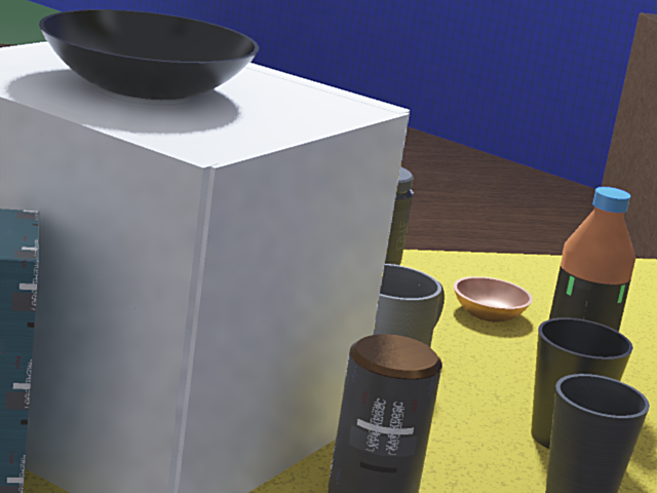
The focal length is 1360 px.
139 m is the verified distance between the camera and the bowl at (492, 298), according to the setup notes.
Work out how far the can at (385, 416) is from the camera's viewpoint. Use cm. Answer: 94 cm.
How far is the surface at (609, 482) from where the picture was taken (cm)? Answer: 99 cm.
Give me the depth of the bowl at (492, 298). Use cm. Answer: That 139 m doesn't fit this picture. I'd estimate 139 cm.
